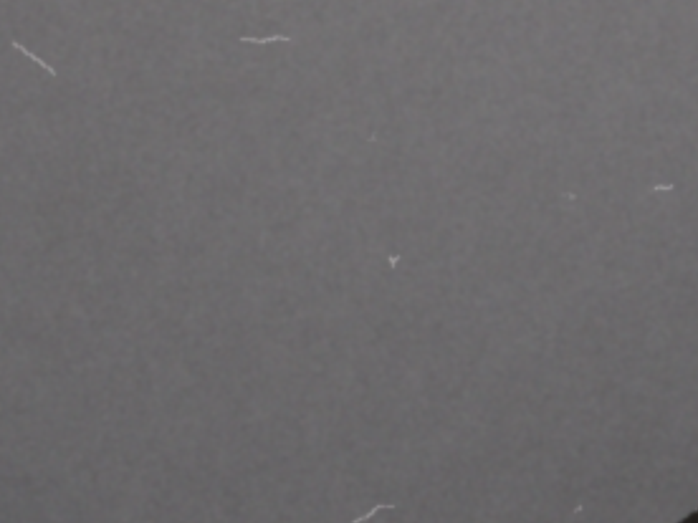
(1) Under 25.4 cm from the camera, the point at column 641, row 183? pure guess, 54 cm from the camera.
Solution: No.
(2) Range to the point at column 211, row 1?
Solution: 36.2 cm.
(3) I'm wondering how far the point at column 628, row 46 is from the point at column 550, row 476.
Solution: 12.1 cm.
